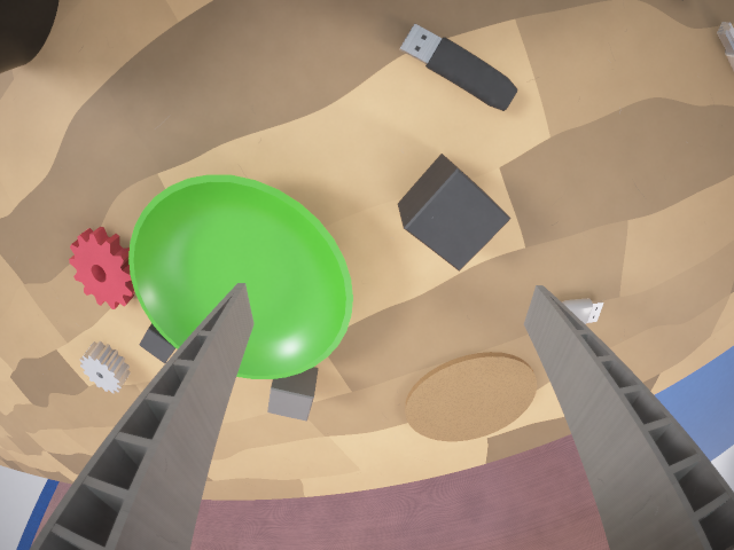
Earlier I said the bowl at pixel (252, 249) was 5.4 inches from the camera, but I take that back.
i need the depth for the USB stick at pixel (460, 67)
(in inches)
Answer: 4.4 inches
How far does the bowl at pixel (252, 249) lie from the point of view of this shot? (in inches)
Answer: 6.1 inches
